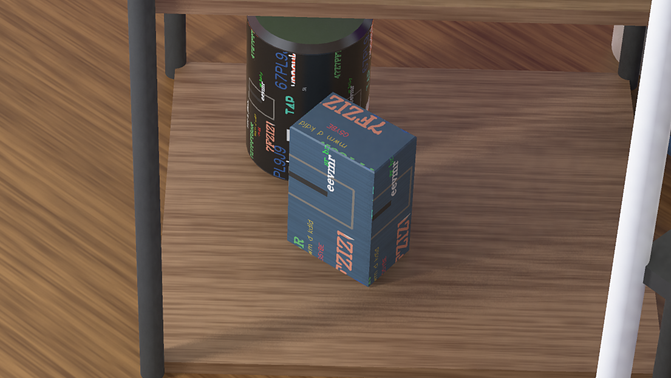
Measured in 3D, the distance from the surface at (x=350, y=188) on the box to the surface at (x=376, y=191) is 1.7 cm.
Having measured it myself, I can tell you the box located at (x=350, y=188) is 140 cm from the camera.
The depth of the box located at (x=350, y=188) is 140 cm.
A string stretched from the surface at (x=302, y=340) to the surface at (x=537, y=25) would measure 32.7 cm.
